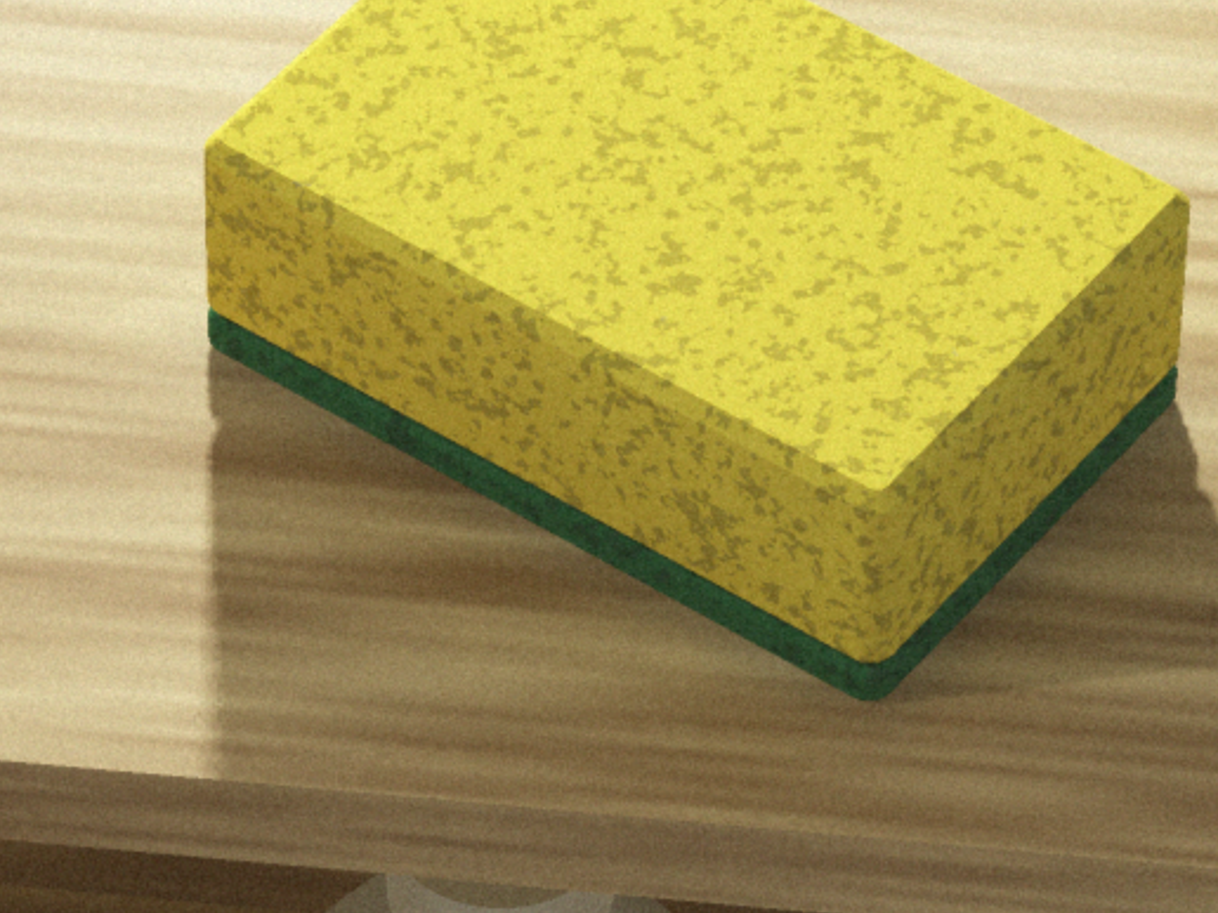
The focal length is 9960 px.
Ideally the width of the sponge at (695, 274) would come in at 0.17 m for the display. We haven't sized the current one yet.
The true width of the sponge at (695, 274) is 0.08 m.
